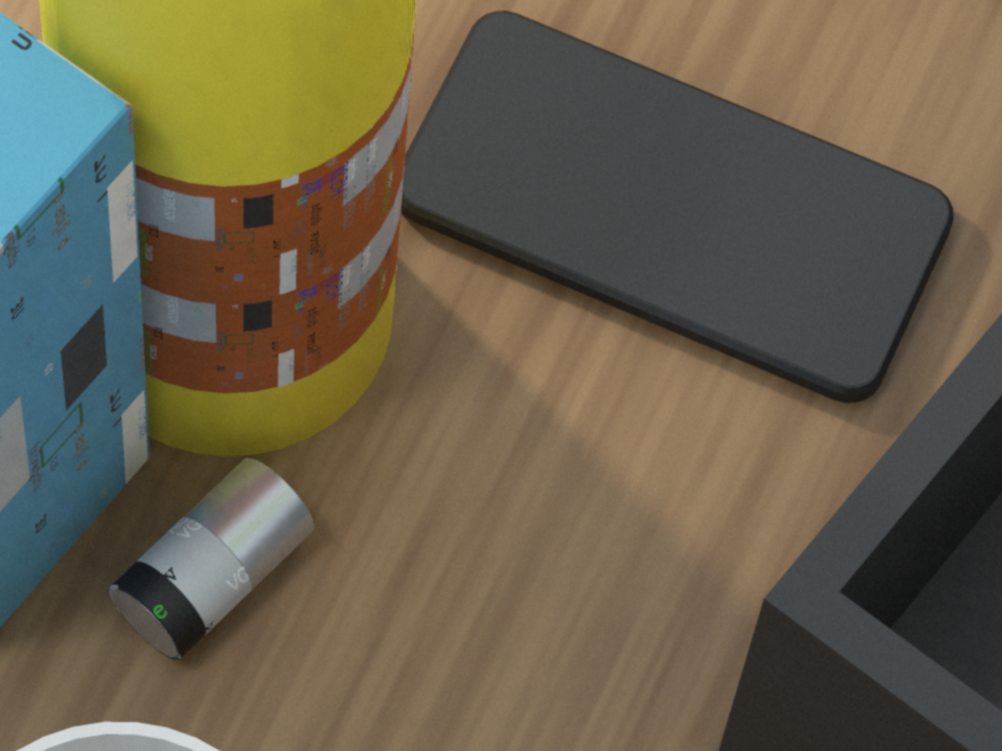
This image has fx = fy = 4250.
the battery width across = 1 in
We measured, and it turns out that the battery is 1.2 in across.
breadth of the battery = 1.2 in
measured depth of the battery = 51.1 in
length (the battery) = 2.6 in
